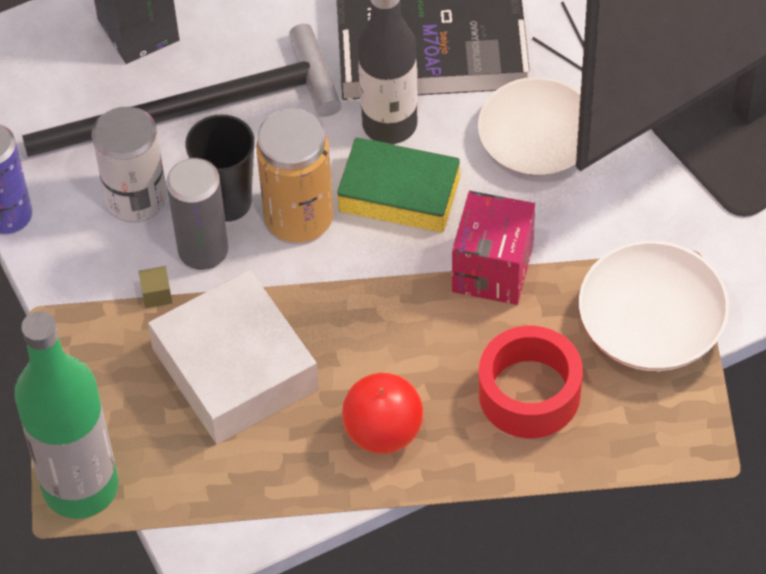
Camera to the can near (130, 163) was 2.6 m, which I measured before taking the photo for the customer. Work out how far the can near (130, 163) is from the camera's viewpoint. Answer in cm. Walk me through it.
Depth ~ 260.0 cm (your figure)
There's nothing to calculate: the depth is 260.0 cm.
